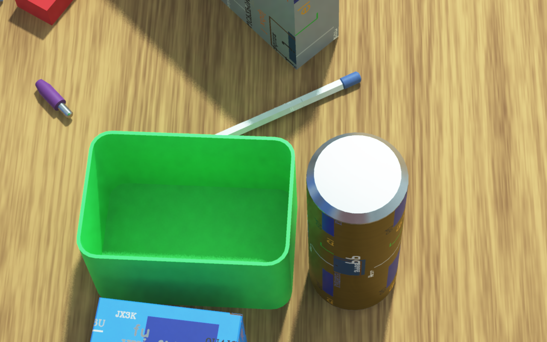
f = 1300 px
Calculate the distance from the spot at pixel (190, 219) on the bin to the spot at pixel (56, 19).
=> 0.179 m
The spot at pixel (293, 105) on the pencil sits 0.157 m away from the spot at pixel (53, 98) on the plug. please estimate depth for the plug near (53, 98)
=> 0.849 m
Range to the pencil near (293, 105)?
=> 0.842 m
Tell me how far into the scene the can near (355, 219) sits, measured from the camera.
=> 0.667 m
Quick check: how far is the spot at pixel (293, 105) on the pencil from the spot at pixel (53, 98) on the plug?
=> 0.157 m
